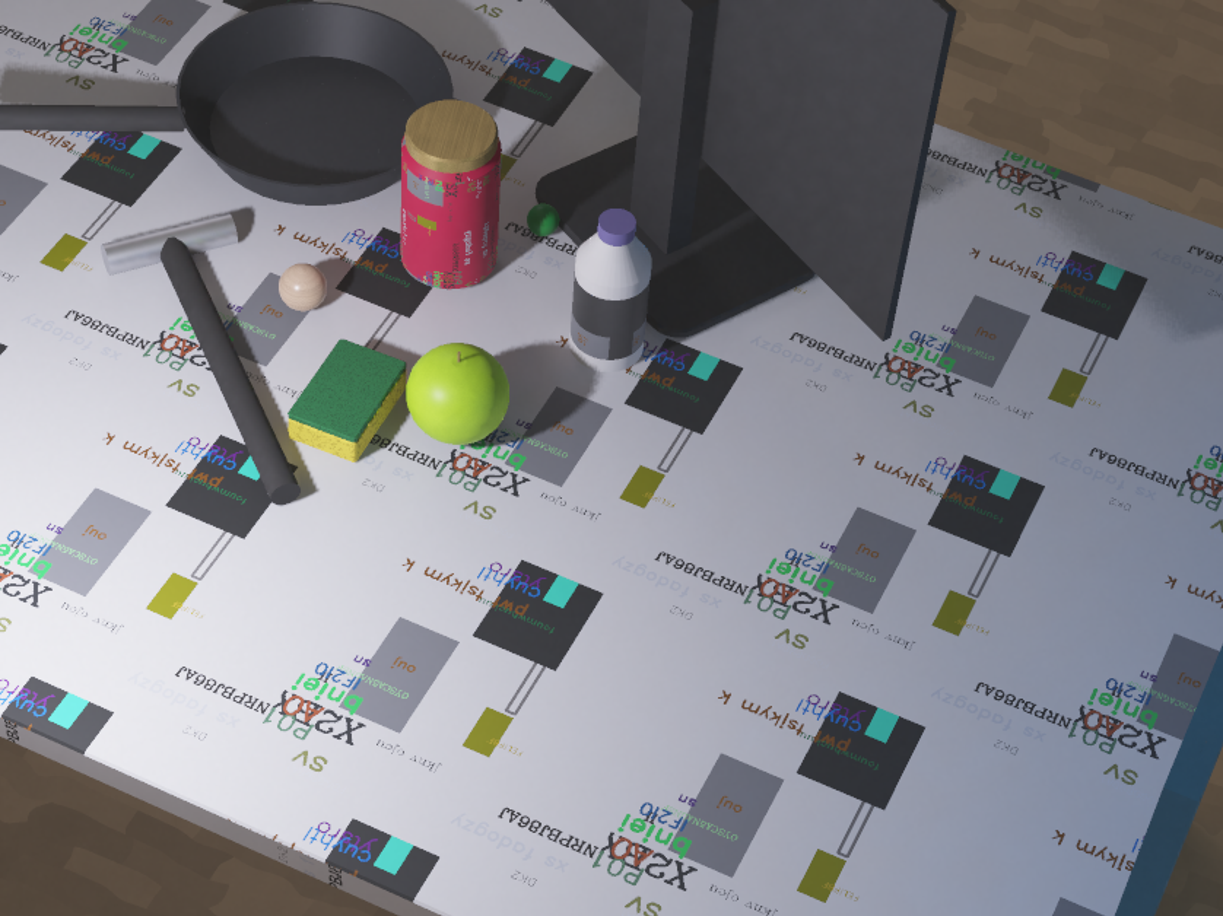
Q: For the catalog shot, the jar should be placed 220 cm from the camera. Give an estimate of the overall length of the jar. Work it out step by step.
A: Depth ~ 228.3 cm
Edges: (451, 99), (451, 288)
Size in the image = 288 - 99 = 189 px
Focal length ~ 2760 px
Physical size = depth * size in the image / focal length = 228.3 * 189 / 2760 = 15.6 cm
